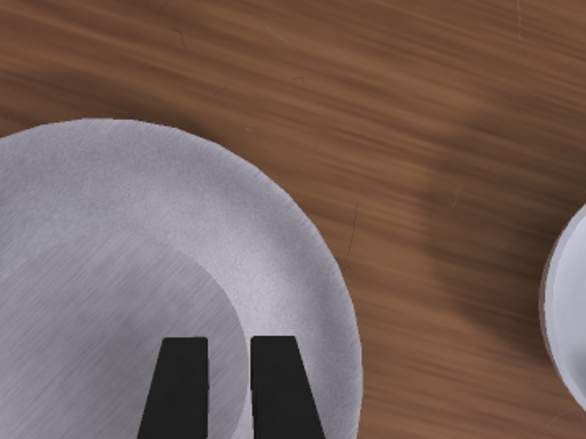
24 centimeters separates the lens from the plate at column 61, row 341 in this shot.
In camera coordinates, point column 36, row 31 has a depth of 26 centimeters.
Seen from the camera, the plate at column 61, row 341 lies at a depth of 24 centimeters.
